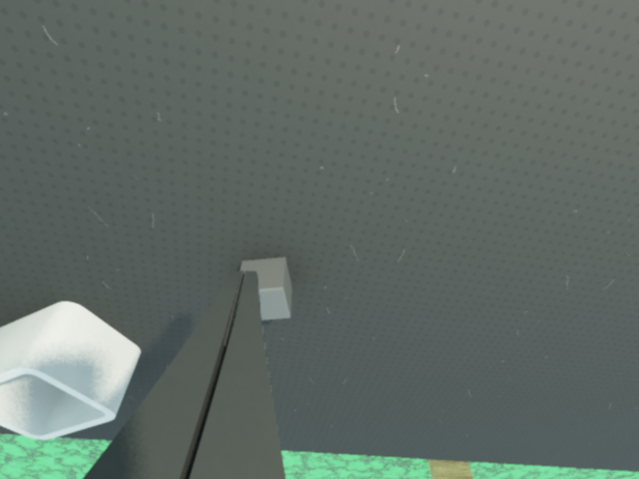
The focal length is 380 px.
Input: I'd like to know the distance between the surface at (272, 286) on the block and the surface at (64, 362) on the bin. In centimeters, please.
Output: 17.4
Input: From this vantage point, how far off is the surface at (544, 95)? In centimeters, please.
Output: 21.4
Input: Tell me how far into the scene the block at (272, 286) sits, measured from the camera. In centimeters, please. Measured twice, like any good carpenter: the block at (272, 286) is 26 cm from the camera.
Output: 26
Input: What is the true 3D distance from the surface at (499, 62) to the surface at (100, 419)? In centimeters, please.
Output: 38.4
